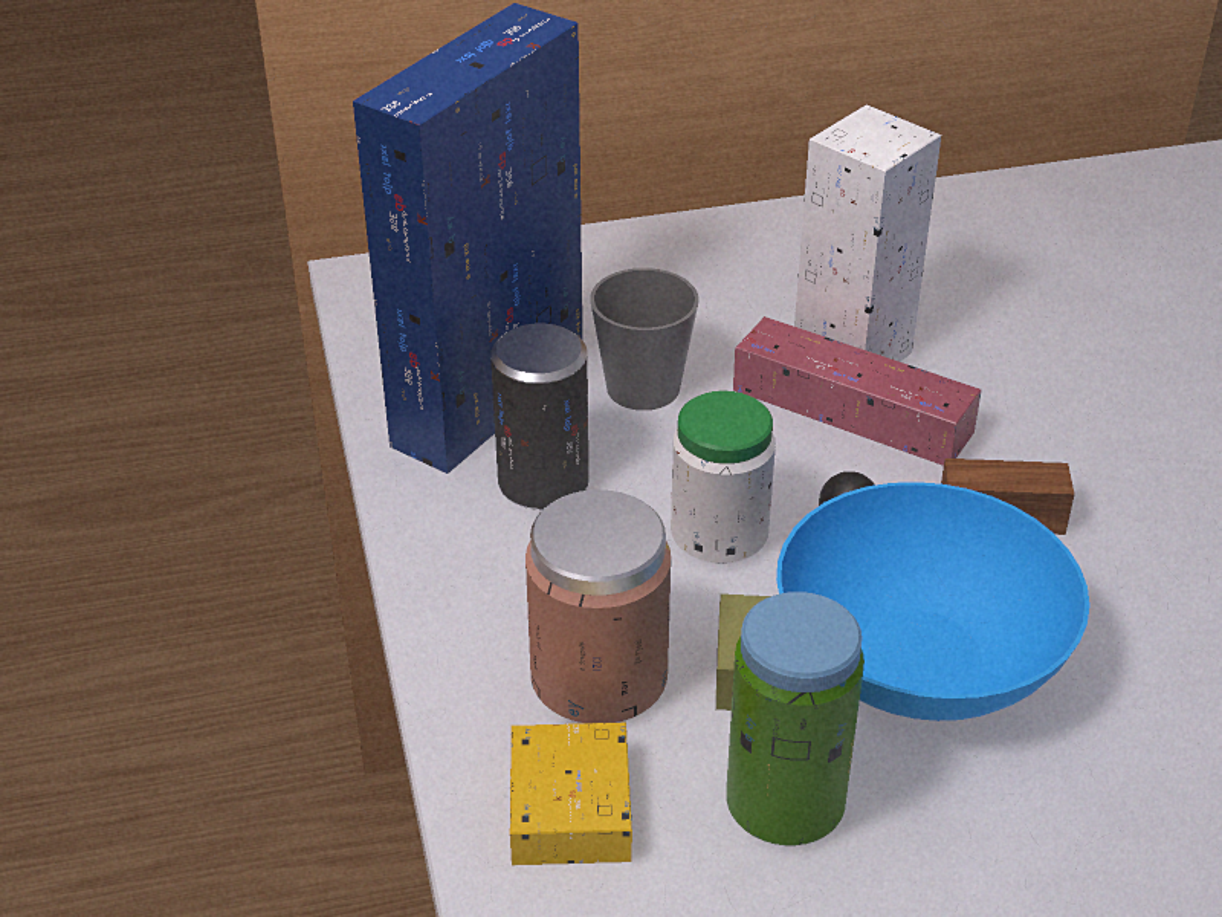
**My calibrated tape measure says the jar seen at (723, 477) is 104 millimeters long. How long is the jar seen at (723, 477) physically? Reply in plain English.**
104 millimeters.

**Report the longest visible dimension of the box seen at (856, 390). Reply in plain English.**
It's 167 millimeters long.

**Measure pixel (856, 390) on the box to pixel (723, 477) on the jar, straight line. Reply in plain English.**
I get 167 millimeters.

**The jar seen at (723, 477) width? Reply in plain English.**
59 millimeters

